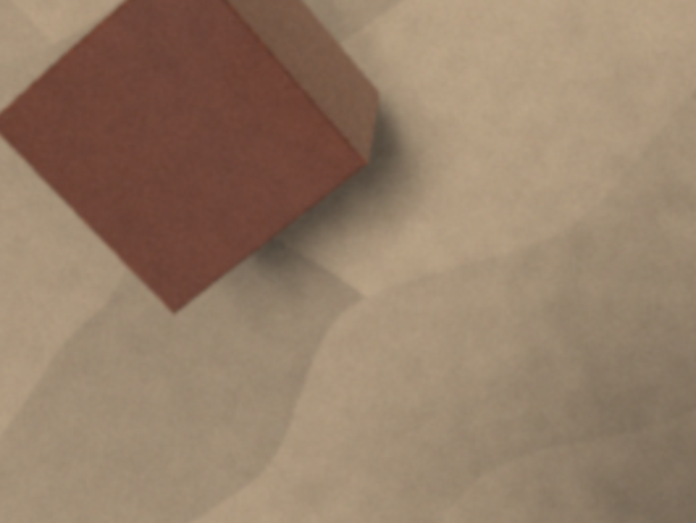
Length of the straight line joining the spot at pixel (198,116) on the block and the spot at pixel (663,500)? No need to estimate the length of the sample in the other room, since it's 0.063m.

0.139m.

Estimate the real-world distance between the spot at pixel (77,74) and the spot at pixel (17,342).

0.087m.

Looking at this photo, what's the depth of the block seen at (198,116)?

0.21m.

